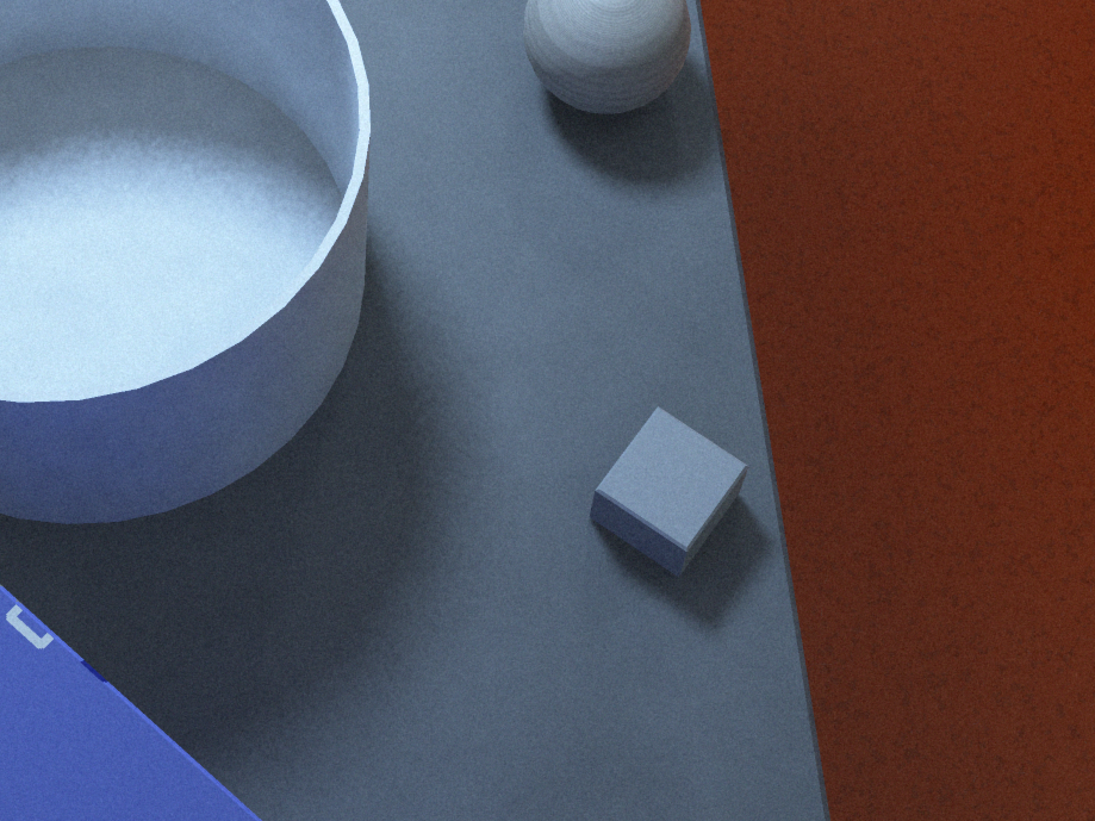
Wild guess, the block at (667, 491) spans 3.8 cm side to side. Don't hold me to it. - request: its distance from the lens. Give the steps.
True size ~ 3.4 cm
Edges: (619, 458), (716, 523)
Size in pixels = sqrt((716 - 619)**2 + (523 - 458)**2) = 117 px
Focal length ~ 2350 px
Distance from the camera = focal length * true size / size in pixels = 2350 * 3.4 / 117 = 68.3 cm
